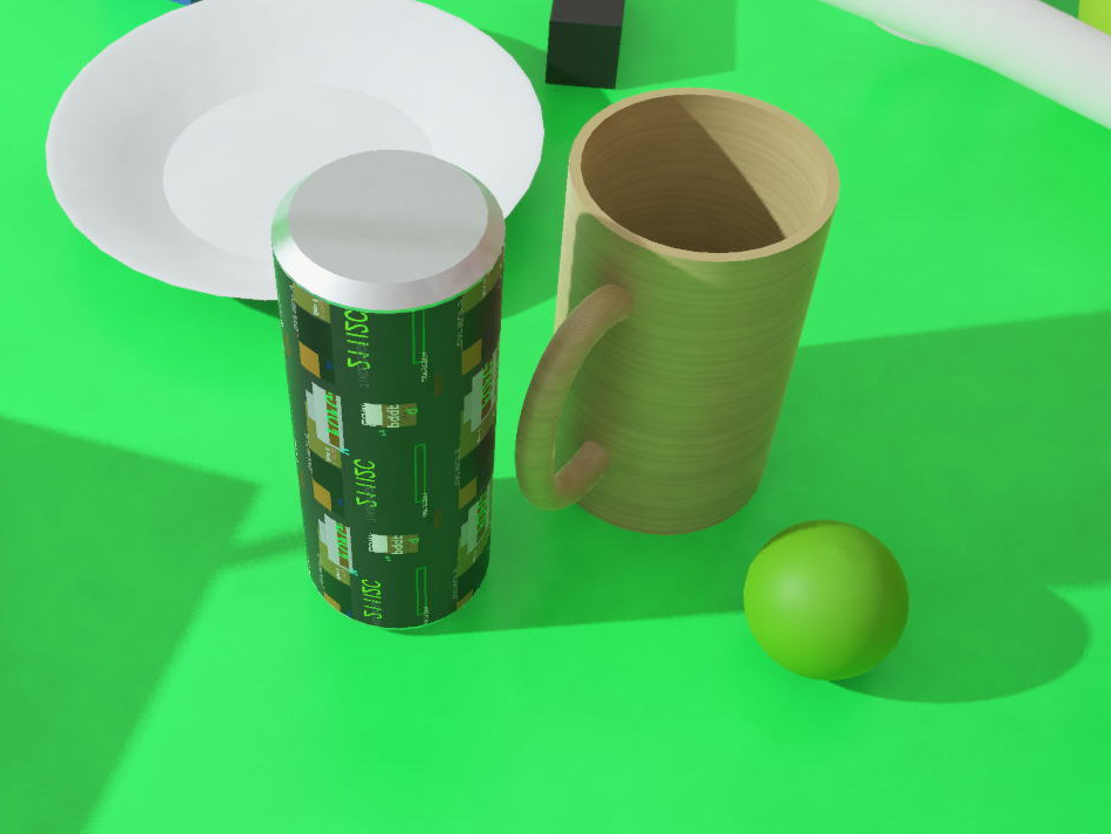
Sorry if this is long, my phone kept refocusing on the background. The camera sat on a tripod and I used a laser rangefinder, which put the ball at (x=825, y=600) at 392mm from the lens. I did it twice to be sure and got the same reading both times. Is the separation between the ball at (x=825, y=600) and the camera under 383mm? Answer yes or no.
No.
